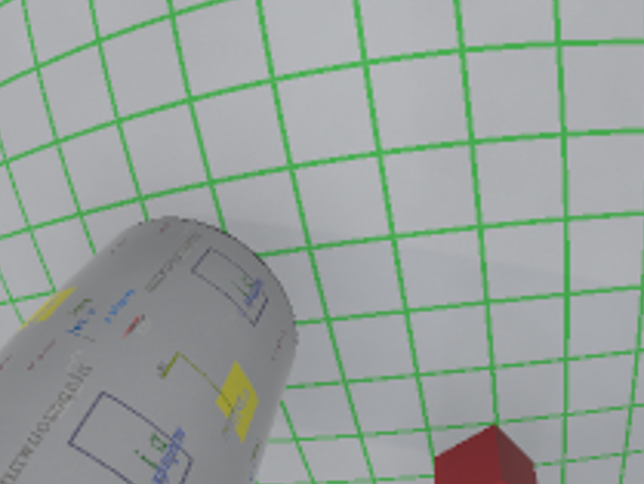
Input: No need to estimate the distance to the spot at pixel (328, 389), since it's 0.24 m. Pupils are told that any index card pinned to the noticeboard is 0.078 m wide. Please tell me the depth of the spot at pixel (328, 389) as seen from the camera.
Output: 0.24 m
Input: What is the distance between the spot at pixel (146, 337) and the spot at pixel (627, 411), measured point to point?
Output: 0.209 m
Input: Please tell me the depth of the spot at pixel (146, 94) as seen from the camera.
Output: 0.199 m
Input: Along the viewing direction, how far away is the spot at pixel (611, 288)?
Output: 0.195 m
